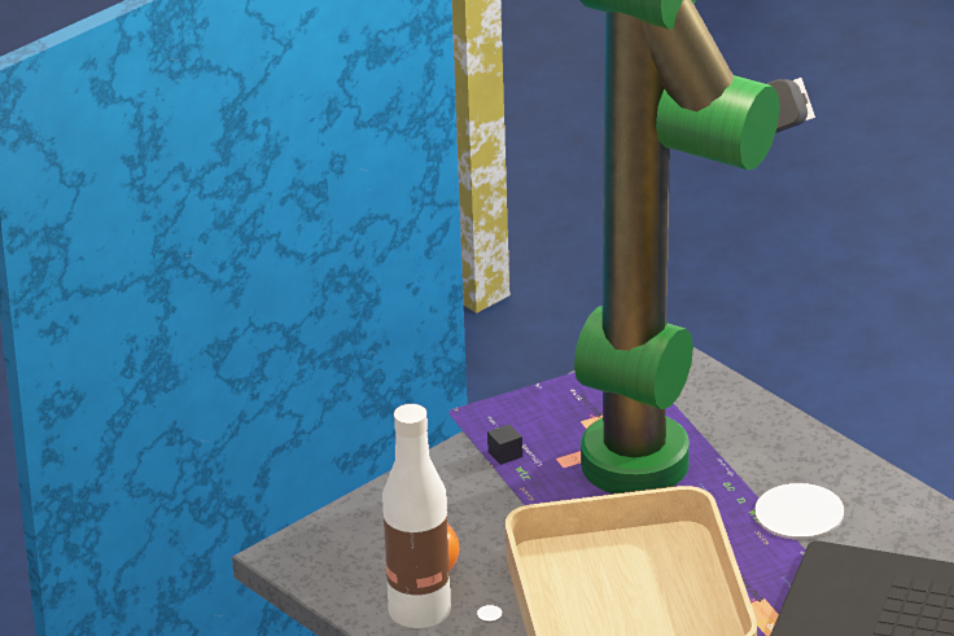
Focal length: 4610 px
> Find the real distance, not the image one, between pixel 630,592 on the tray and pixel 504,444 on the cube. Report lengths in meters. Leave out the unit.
0.25
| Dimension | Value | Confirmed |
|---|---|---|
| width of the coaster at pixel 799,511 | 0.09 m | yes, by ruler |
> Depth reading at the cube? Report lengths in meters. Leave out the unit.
4.84
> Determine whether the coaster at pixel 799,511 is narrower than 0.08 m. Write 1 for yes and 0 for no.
0
